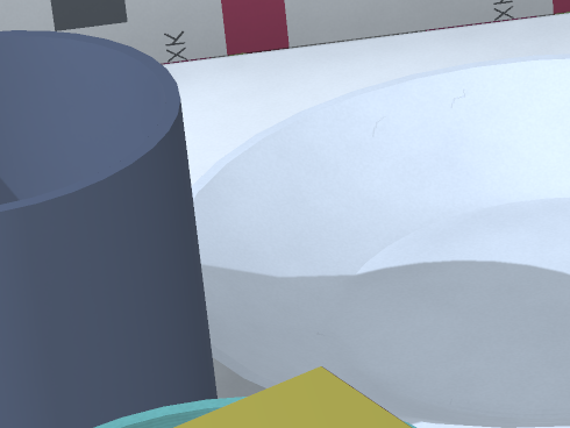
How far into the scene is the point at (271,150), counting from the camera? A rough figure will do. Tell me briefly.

That's 83cm.

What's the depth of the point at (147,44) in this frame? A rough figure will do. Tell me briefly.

Approximately 93cm.

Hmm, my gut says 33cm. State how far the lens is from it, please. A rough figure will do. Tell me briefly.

Its depth is about 93cm.

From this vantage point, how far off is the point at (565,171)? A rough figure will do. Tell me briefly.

I'd say 83cm.

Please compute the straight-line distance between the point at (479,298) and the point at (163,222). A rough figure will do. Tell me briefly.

They're about 14cm apart.

